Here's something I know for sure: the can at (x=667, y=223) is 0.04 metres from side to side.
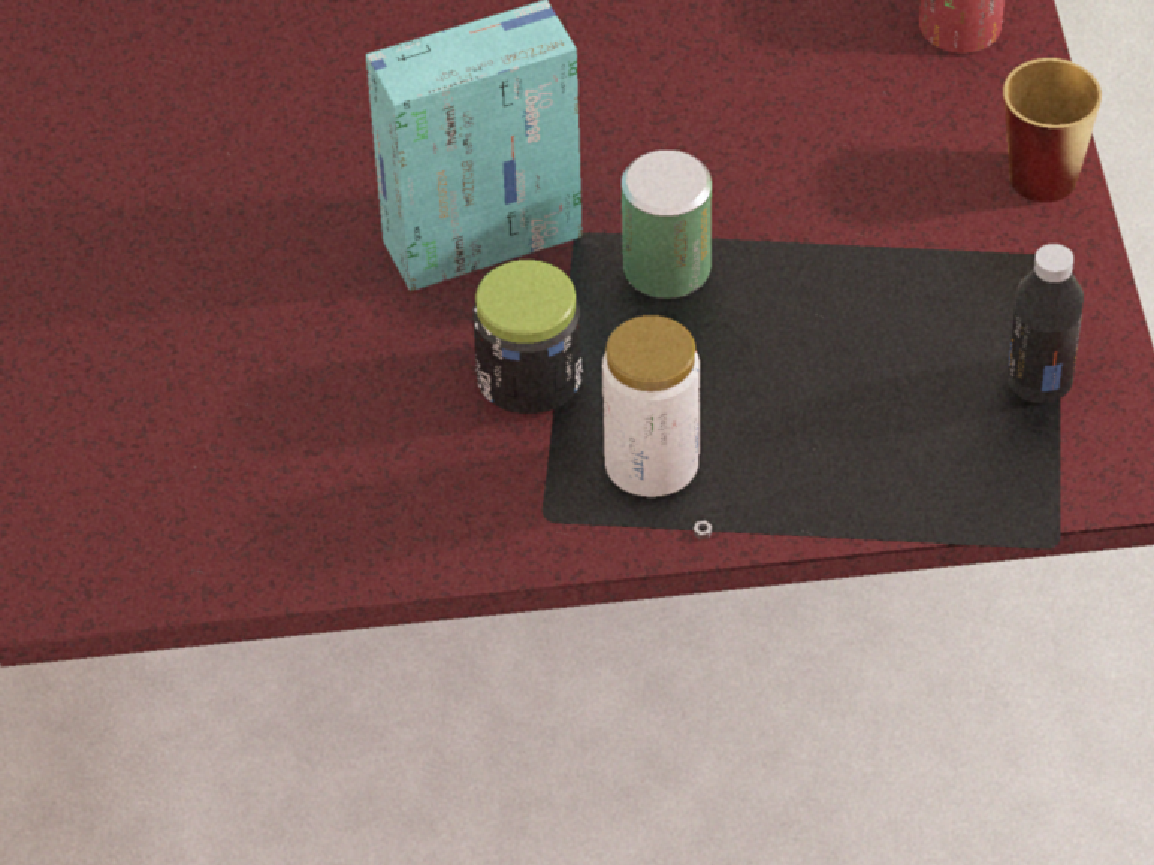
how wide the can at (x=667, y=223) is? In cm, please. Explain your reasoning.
Real span ≈ 4.0 cm, as given
Answer: 4.0 cm
